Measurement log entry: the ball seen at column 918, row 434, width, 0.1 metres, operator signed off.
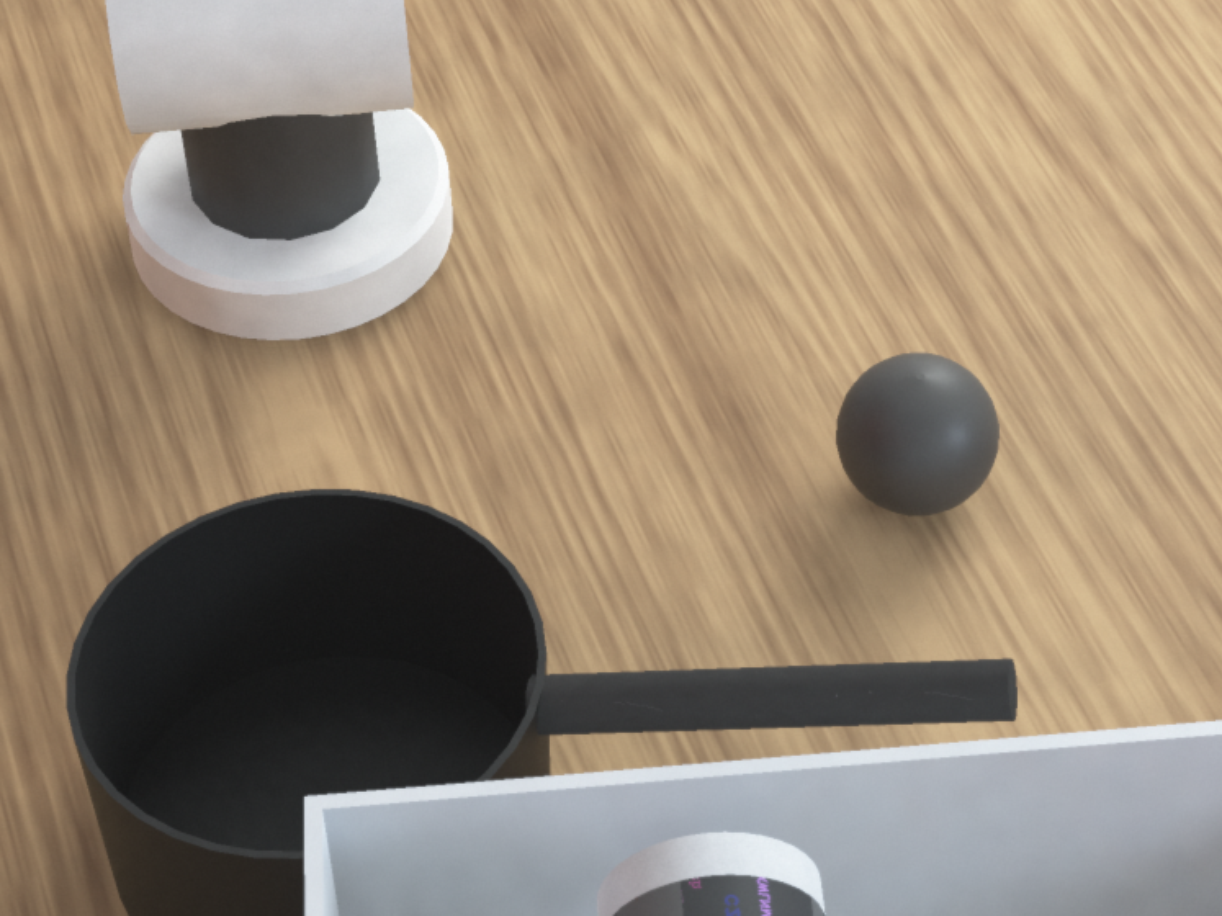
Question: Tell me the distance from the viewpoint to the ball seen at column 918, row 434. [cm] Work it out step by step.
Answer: Real size = 10.0 cm, as given
Edges: (836, 434), (998, 434)
Size in pixels = 998 - 836 = 162 px
Focal length ~ 3200 px
Depth = focal length * real size / size in pixels = 3200 * 10.0 / 162 = 197.5 cm
